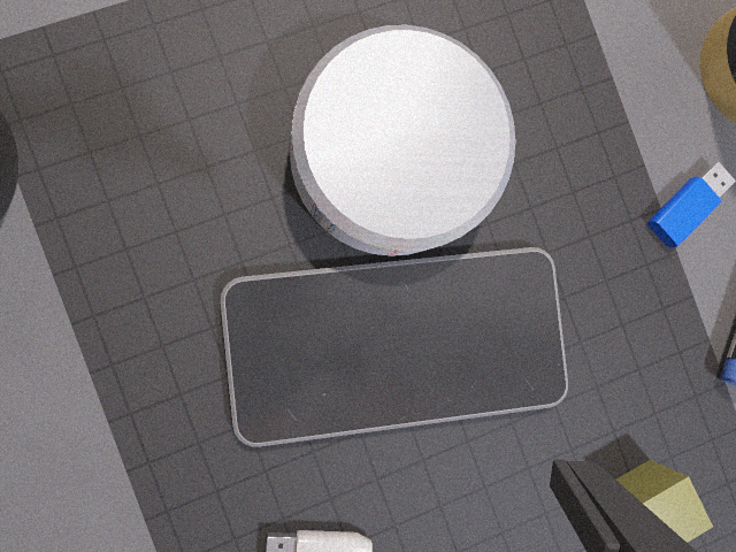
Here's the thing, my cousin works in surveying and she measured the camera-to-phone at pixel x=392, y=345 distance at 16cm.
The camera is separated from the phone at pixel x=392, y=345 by 16cm.
